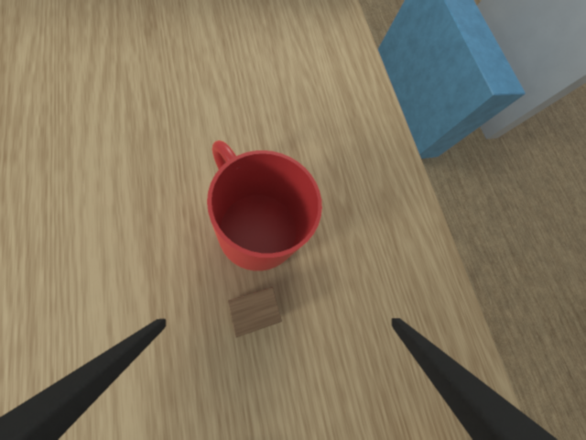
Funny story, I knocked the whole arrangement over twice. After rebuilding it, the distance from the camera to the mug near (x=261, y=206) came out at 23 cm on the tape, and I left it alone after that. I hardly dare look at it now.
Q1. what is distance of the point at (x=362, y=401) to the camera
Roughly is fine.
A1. 20 cm

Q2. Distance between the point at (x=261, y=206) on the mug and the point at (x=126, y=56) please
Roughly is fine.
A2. 21 cm

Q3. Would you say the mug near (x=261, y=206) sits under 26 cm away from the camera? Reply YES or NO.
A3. YES

